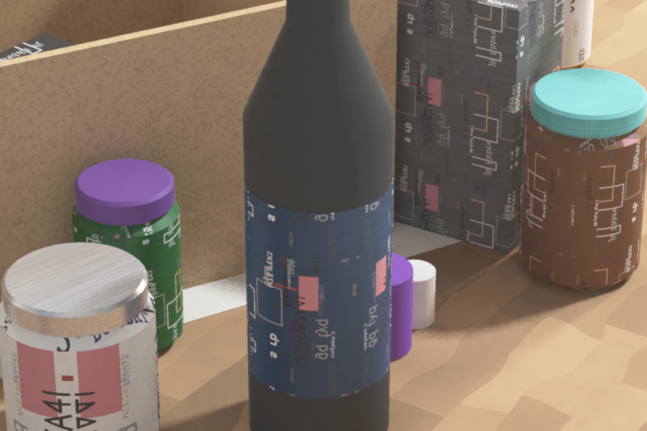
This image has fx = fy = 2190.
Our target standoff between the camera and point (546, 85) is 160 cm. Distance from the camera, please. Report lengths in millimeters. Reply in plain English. 1288 mm.
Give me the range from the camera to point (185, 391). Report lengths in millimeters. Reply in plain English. About 1215 mm.
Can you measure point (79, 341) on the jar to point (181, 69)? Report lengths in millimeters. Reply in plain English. 203 mm or so.
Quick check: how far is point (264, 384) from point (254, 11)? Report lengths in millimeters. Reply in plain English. My estimate is 229 mm.
